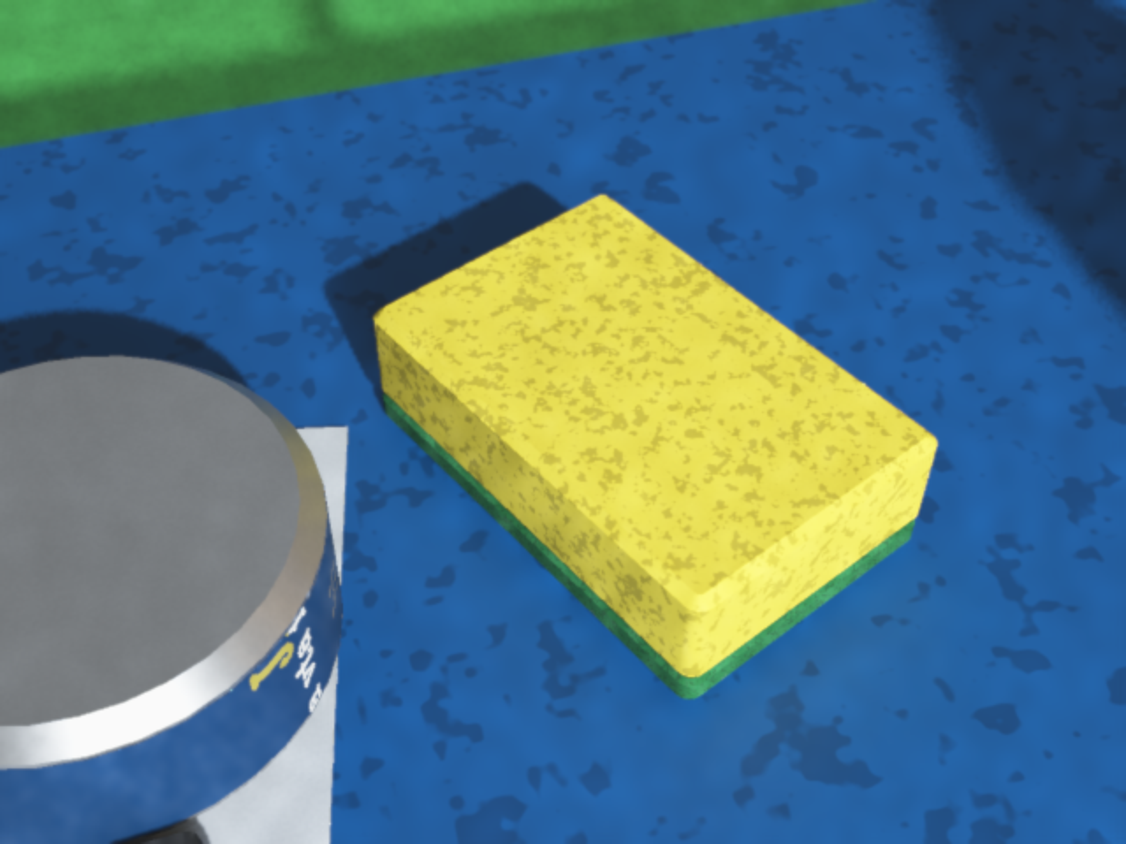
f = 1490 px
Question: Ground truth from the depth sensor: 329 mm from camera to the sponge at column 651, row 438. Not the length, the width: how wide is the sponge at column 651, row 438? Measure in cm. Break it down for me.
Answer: Depth = 32.9 cm (from the question)
Edges: (524, 548), (758, 306)
Span in pixels = √((758 − 524)² + (548 − 306)²) = 337 px
True span = depth × span in pixels / focal length = 32.9 × 337 / 1490 = 7.4 cm
